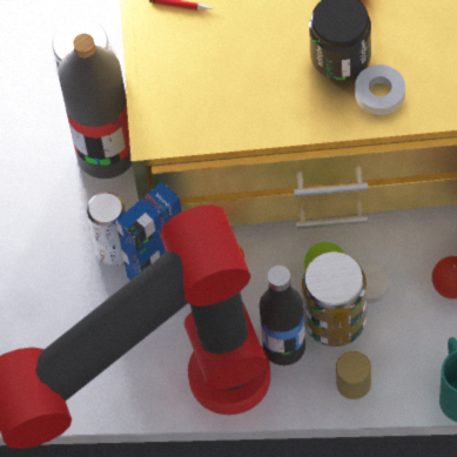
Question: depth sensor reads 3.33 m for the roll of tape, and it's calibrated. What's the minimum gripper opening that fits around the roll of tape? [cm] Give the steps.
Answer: Depth = 333.0 cm (from the question)
Edges: (355, 89), (404, 89)
Size in the image = 404 − 355 = 49 px
Focal length ≈ 2430 px
Actual size = depth × size in the image / focal length = 333.0 × 49 / 2430 = 6.7 cm
